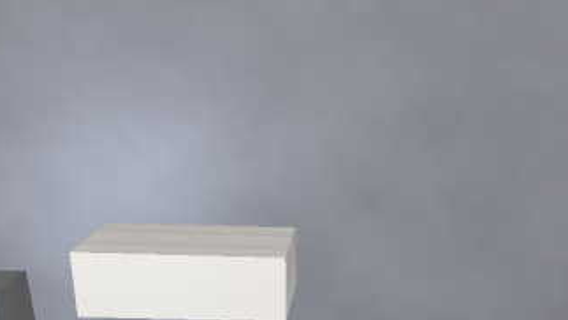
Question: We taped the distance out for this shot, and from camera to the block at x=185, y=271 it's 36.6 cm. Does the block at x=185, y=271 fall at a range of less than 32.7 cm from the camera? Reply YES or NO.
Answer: NO

